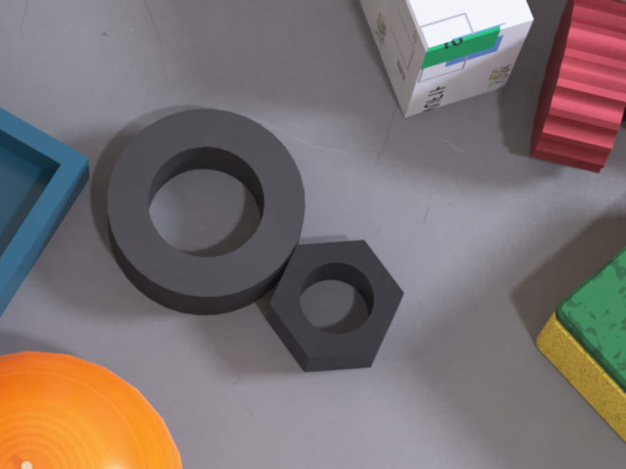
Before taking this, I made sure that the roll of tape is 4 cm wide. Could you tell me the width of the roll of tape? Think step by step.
Actual size = 4.0 cm, as given
No estimate is needed, so the answer is 4.0 cm.
